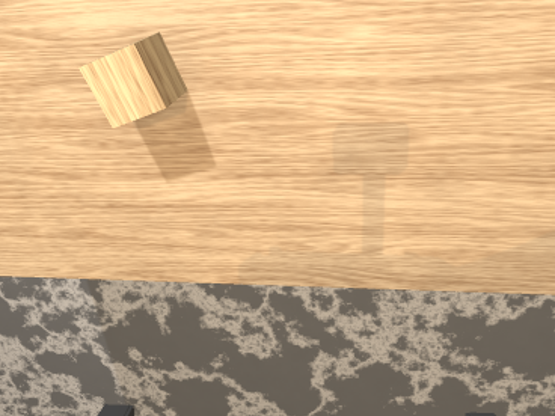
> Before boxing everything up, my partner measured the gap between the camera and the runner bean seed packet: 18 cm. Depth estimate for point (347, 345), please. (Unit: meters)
around 1.307m
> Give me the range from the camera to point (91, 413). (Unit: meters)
around 1.609m
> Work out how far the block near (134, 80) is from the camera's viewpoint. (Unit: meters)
around 0.371m
